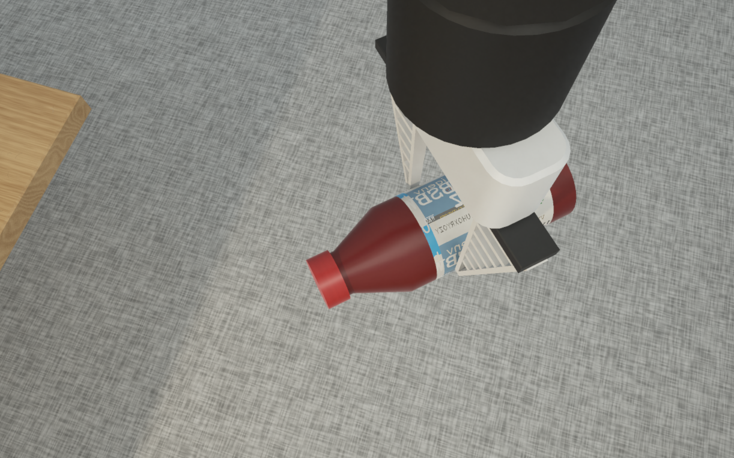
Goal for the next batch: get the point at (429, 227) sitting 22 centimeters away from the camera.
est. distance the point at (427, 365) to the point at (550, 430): 25.2 centimeters
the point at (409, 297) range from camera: 114.5 centimeters
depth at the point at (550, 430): 105.5 centimeters
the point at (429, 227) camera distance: 29.7 centimeters
